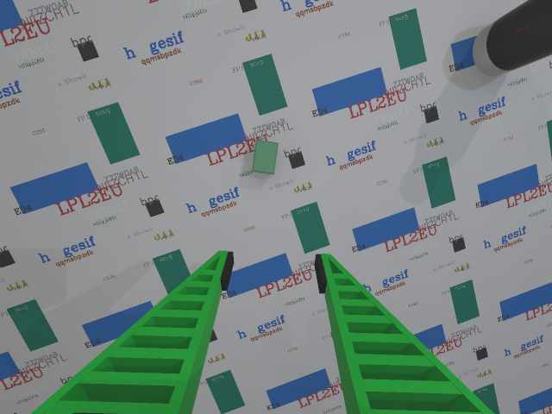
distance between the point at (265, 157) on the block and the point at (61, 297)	249 millimeters.
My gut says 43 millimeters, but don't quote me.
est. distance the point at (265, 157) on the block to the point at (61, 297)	249 millimeters.
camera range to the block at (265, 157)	224 millimeters.
